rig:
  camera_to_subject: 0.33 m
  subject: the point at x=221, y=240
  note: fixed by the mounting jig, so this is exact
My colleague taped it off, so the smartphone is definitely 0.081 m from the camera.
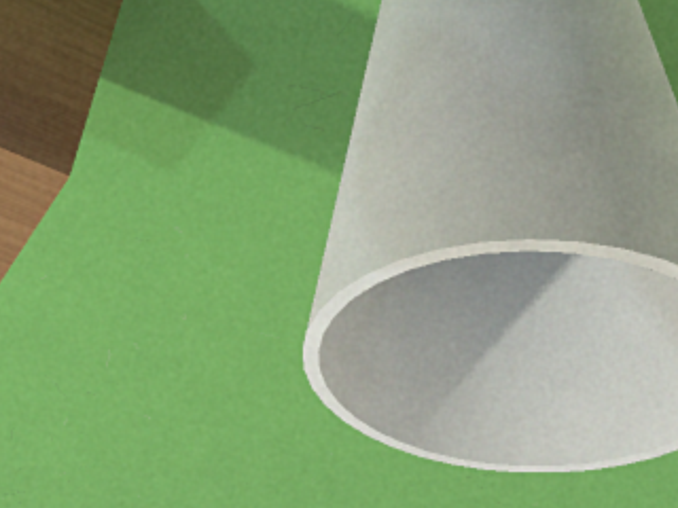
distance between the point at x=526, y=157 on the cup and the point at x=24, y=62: 0.1 m.
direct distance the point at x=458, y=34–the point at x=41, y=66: 0.081 m.
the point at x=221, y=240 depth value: 0.33 m.
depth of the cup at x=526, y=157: 0.165 m.
